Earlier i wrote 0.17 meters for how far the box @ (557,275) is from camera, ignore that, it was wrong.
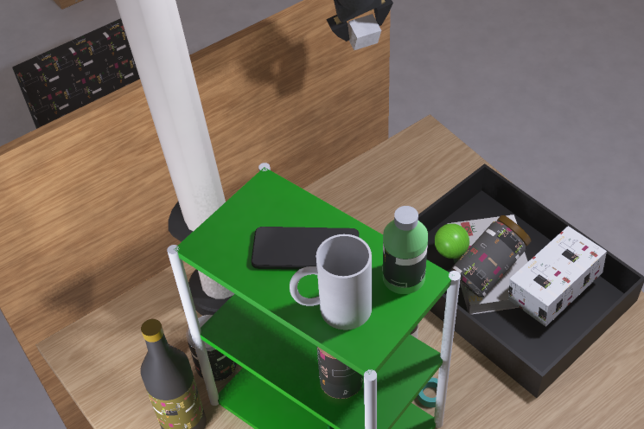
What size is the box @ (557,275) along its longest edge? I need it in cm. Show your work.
Depth ≈ 173.7 cm
Opposite edges: (521, 308), (591, 241)
Apparent span = √((591 − 521)² + (308 − 241)²) = 97 px
Focal length ≈ 950 px
True span = depth × apparent span / focal length = 173.7 × 97 / 950 = 17.7 cm
